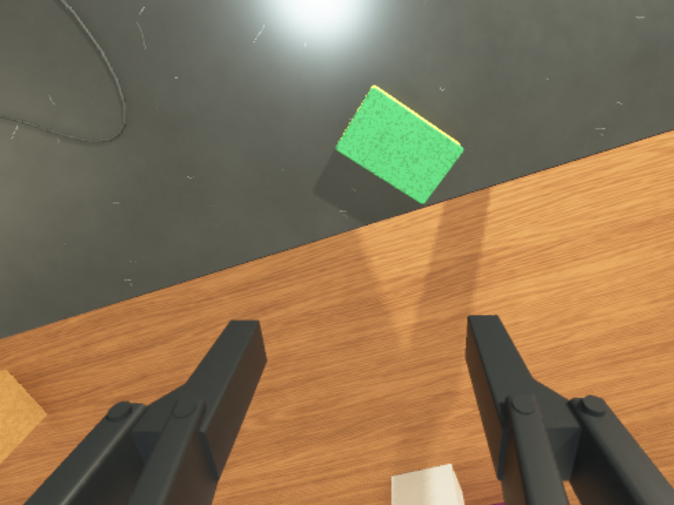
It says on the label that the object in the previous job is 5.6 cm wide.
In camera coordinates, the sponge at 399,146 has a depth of 31.7 cm.
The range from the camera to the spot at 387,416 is 183.4 cm.
